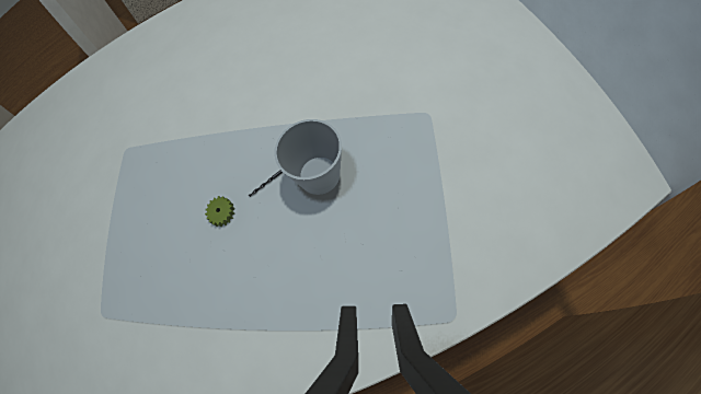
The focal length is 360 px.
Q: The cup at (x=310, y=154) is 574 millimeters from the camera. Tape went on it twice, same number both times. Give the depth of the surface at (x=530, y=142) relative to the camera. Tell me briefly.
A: The z-distance from the camera to the surface at (x=530, y=142) is 565 millimeters.
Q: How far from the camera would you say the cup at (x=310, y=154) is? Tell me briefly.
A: Seen from the camera, the cup at (x=310, y=154) lies at a depth of 574 millimeters.
